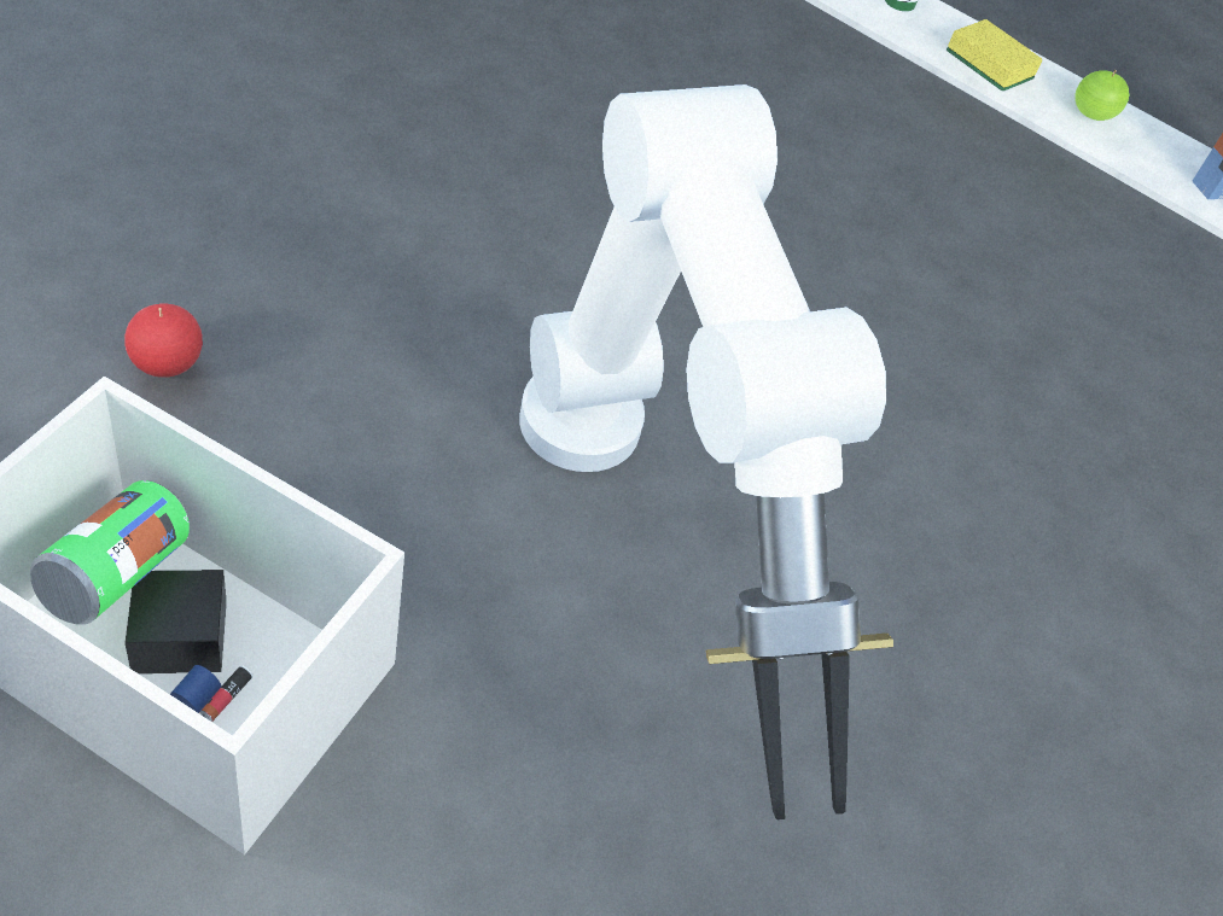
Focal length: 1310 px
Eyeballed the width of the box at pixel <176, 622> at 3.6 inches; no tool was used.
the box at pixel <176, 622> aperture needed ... 3 inches
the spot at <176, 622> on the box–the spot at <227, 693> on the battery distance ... 2.8 inches
